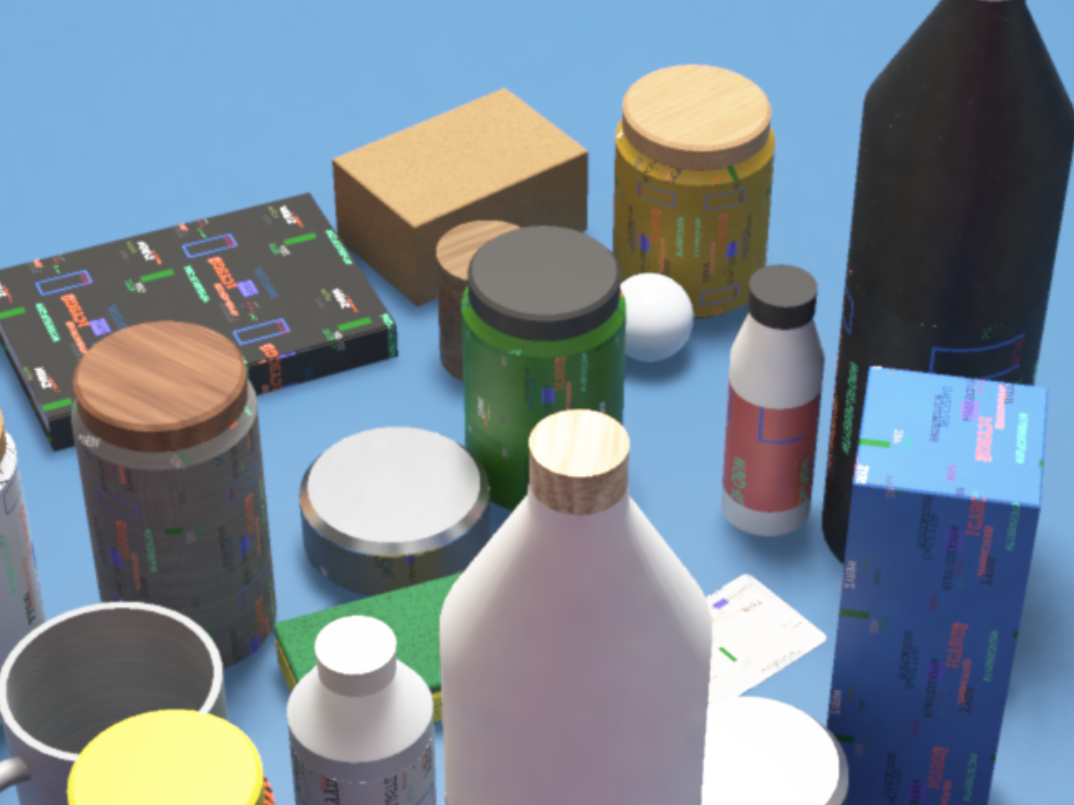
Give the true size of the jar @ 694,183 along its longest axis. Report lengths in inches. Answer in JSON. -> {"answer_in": 4.7}
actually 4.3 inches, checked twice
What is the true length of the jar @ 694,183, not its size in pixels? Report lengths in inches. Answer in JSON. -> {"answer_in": 4.3}
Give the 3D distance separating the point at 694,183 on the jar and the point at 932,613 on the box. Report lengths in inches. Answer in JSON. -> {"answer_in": 13.4}
